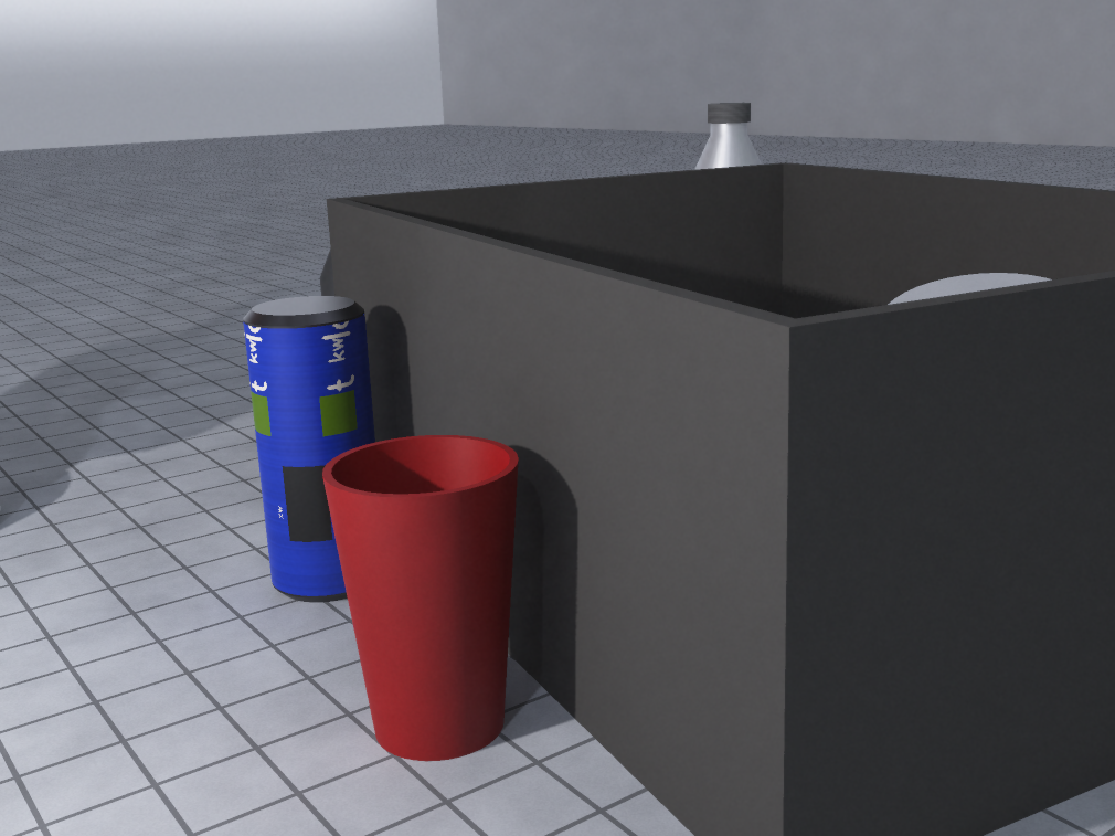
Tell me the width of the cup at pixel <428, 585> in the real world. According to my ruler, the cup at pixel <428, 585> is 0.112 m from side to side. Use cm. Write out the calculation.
True span ≈ 11.2 cm (given)
There's nothing to calculate: the width is 11.2 cm.
